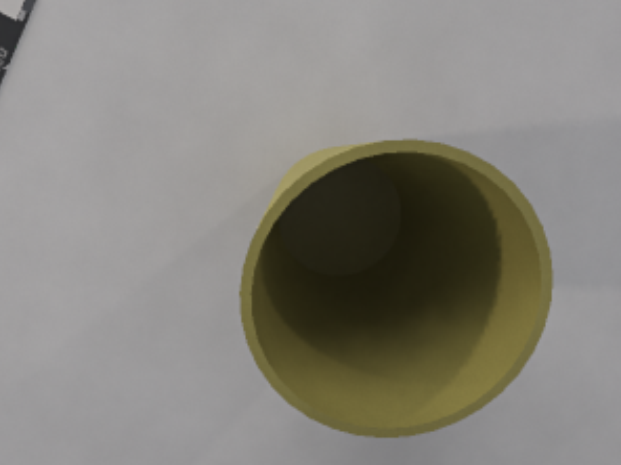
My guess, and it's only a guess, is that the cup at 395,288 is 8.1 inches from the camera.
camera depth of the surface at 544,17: 10.4 inches
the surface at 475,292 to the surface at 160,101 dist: 5.6 inches
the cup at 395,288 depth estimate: 9.9 inches
